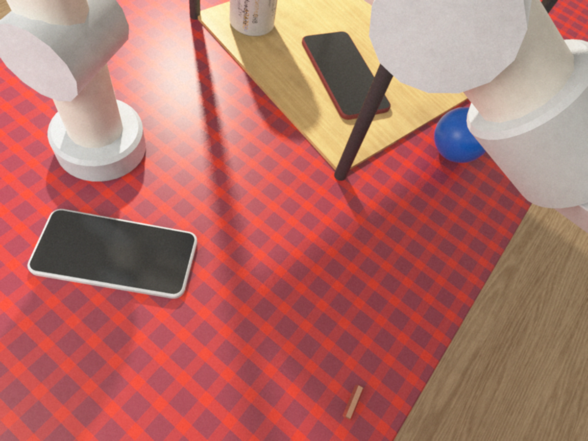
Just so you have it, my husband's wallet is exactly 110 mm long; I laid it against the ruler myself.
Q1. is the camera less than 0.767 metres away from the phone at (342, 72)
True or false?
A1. True

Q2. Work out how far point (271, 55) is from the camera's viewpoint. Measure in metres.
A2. 0.597

